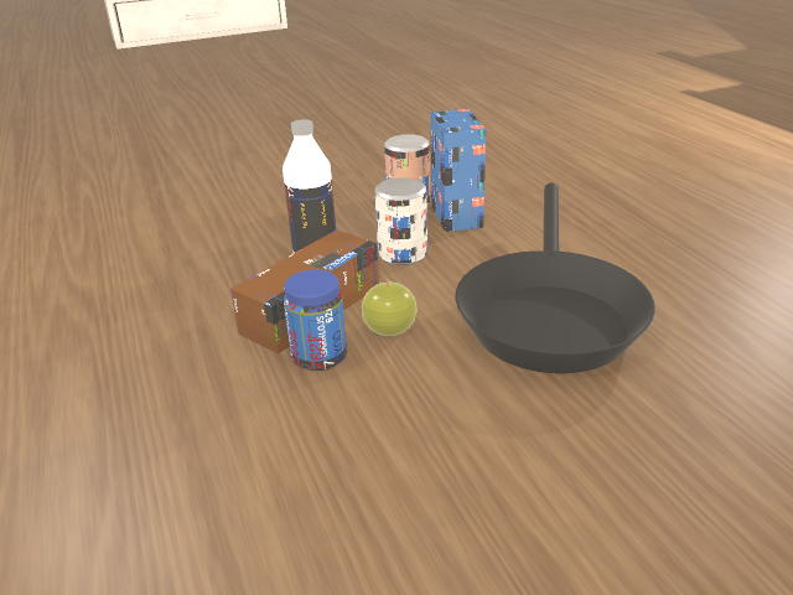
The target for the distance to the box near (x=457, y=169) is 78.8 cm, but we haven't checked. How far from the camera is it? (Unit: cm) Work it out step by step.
Actual size ≈ 18.4 cm
Endpoints: (457, 110), (459, 229)
Size in the image = √((459 - 457)² + (229 - 110)²) = 119 px
Focal length ≈ 740 px
Distance = focal length × actual size / size in the image = 740 × 18.4 / 119 = 114.4 cm
